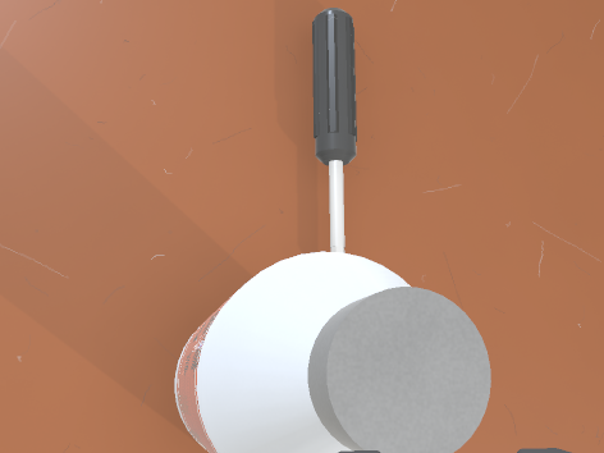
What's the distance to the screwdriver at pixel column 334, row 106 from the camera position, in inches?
11.1 in
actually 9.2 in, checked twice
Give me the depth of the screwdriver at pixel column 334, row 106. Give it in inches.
9.2 in
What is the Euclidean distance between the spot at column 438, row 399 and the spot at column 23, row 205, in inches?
6.4 in
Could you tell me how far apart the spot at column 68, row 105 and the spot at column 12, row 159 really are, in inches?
1 in
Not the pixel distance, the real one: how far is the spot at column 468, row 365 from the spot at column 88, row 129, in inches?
6.6 in
